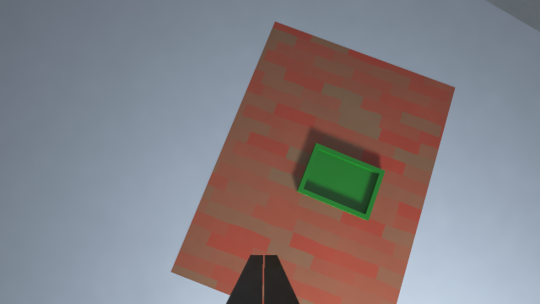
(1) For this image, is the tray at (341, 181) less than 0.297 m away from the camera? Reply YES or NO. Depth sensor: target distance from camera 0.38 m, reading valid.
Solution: NO.
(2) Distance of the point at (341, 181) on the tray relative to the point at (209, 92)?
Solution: Straight line: 0.238 m.
